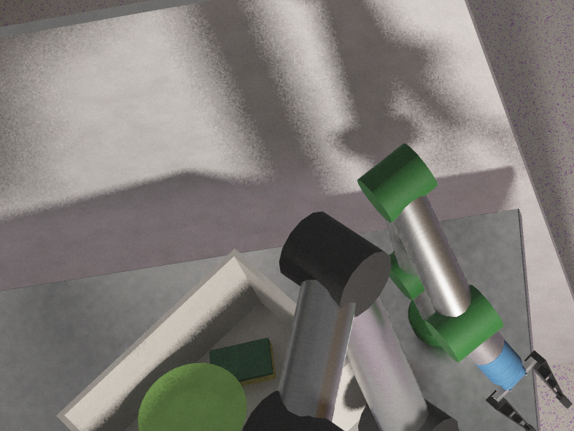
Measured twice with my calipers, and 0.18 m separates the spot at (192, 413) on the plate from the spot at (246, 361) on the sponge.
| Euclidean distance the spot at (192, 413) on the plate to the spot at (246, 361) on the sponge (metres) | 0.18 |
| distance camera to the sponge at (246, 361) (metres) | 5.59 |
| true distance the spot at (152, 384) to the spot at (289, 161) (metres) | 0.57 |
